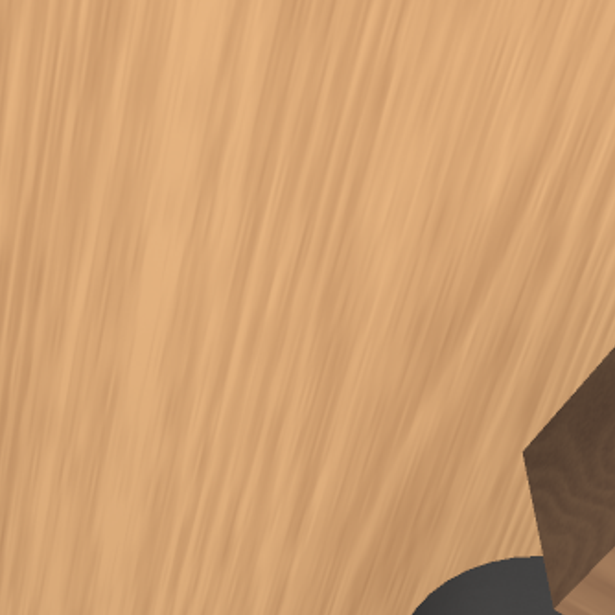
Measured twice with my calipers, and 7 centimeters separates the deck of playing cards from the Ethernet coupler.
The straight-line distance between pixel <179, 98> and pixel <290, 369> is 5.3 centimeters.
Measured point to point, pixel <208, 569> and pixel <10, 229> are 7.9 centimeters apart.
